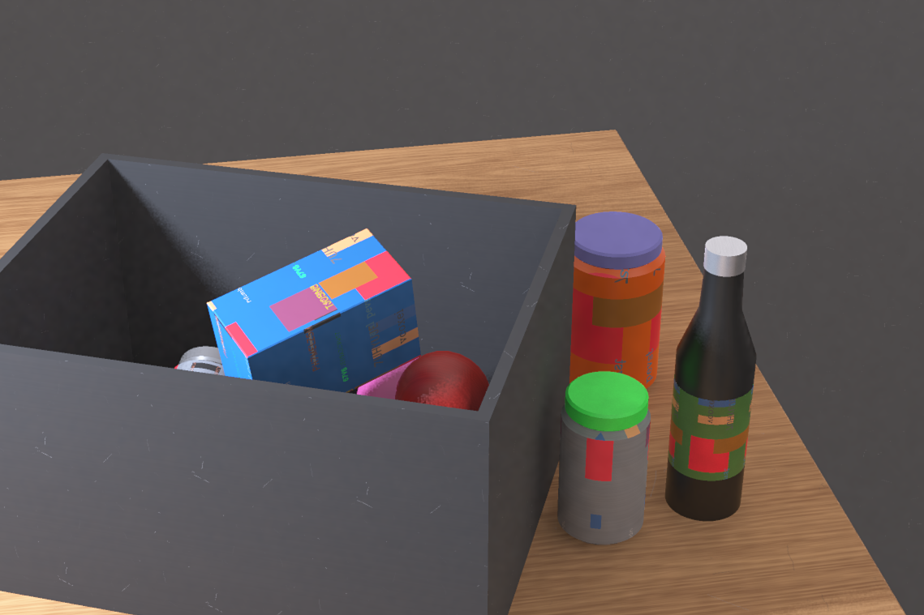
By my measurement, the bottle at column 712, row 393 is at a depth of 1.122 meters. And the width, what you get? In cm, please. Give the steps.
Distance ≈ 112.2 cm (given)
Edges: (674, 374), (753, 382)
Span in the image = √((753 − 674)² + (382 − 374)²) = 79 px
Focal length ≈ 1670 px
Real span = distance × span in the image / focal length = 112.2 × 79 / 1670 = 5.3 cm
